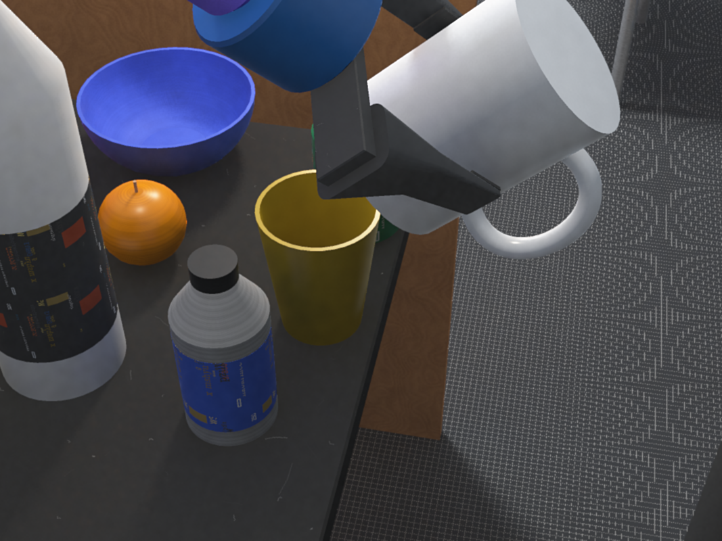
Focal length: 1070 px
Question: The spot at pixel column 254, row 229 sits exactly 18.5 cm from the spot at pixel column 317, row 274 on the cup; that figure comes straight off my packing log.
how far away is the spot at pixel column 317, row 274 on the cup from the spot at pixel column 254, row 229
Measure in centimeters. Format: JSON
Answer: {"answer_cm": 18.5}

